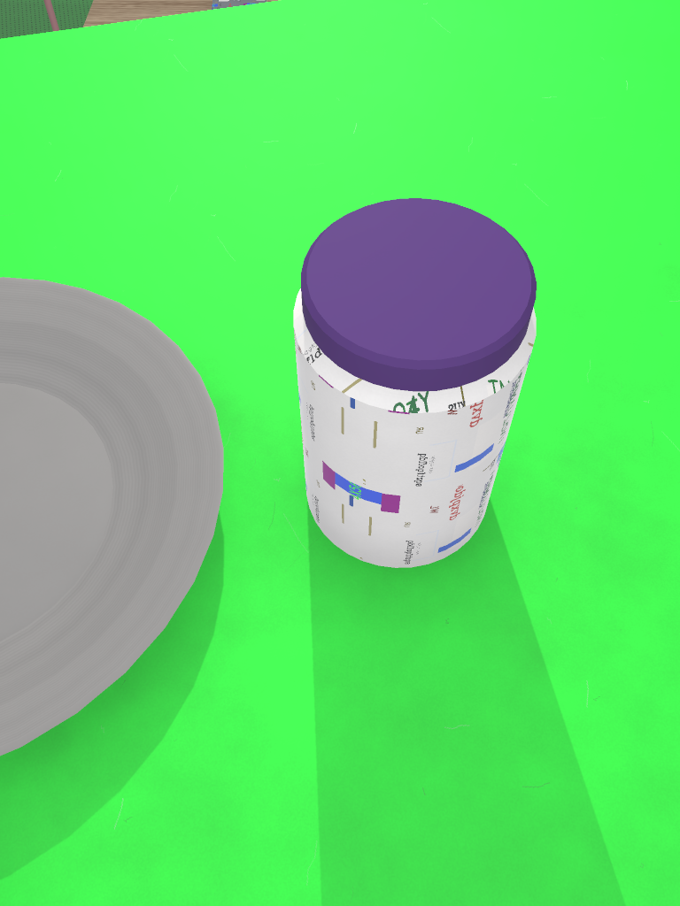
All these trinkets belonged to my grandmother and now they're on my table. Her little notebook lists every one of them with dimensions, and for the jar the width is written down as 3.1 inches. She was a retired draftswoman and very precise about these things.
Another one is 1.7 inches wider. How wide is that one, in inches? That comes to 4.8 inches.
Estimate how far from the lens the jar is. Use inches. It's 10.1 inches away.
